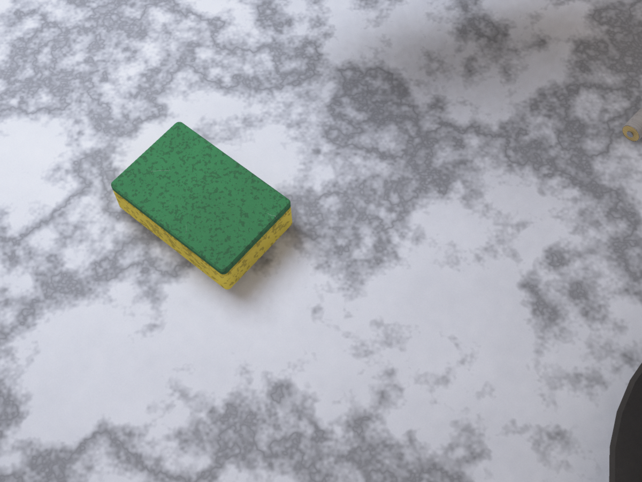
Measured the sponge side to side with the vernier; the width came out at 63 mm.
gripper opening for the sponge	63 mm
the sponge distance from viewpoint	542 mm
